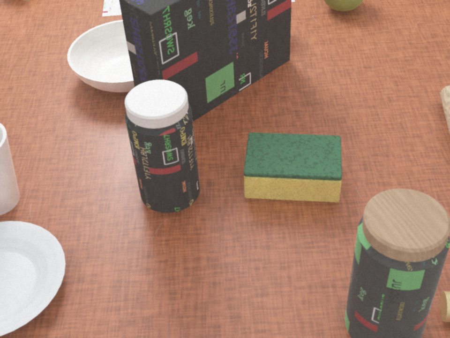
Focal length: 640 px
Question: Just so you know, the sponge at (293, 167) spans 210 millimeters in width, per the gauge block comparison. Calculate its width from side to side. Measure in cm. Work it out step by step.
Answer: Real size ≈ 21.0 cm (given)
There's nothing to calculate: the width is 21.0 cm.
